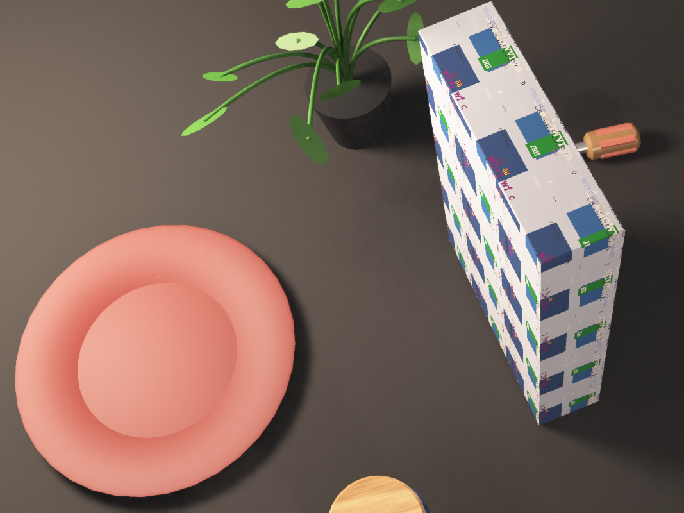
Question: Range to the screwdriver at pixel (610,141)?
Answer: Approx. 97.8 cm.

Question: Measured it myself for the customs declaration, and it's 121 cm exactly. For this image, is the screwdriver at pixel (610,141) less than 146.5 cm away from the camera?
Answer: Yep.

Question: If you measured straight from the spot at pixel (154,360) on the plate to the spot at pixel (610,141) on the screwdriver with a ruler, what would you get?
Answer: Approx. 56 cm.

